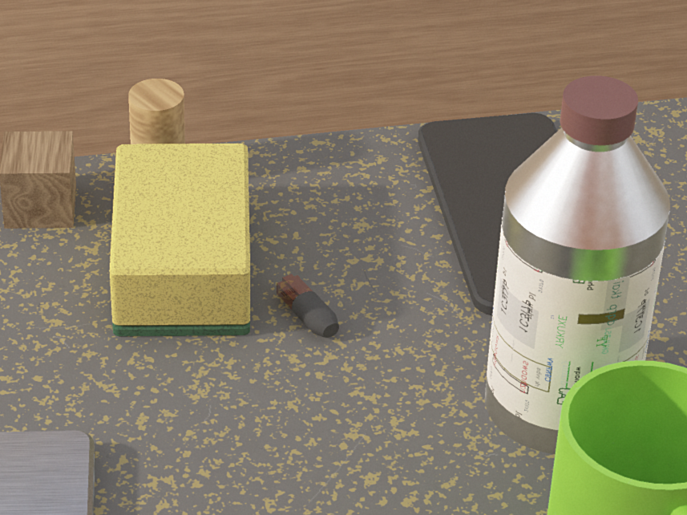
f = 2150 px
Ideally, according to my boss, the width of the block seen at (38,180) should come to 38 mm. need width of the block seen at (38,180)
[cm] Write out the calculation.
Depth ≈ 105.2 cm
Edges: (0, 180), (75, 179)
Apparent size = √((75 - 0)² + (180 - 179)²) = 75 px
Physical size = depth · apparent size / focal length = 105.2 · 75 / 2150 = 3.7 cm
